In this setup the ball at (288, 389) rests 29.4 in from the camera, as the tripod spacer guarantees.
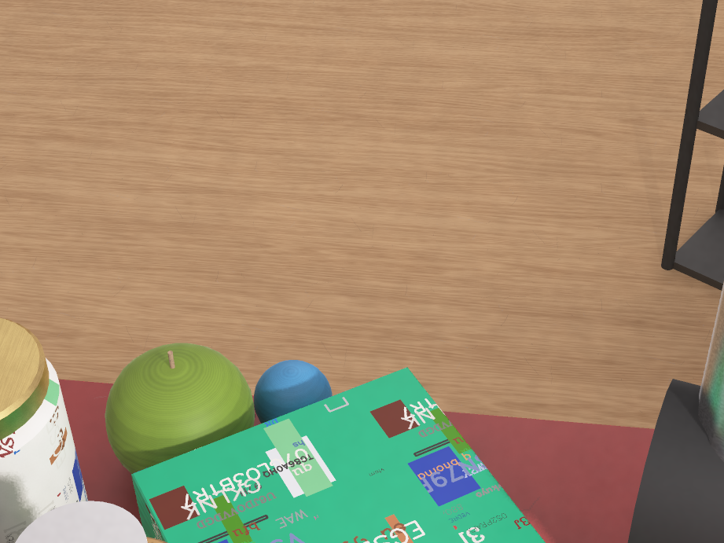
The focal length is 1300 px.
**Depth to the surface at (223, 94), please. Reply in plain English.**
Depth: 105.7 in.

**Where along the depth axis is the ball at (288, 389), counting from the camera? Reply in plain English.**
29.4 in from the camera.

